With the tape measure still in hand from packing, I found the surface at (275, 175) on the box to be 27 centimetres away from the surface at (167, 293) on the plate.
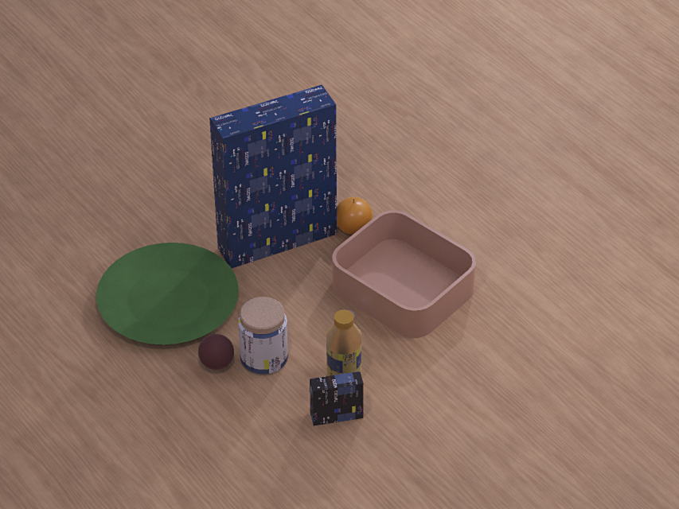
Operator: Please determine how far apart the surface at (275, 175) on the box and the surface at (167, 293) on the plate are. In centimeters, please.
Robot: 27 centimetres
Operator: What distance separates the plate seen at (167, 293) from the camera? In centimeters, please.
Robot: About 319 centimetres
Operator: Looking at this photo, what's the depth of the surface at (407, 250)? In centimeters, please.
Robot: About 326 centimetres
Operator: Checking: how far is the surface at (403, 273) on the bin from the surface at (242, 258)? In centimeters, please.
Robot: About 27 centimetres
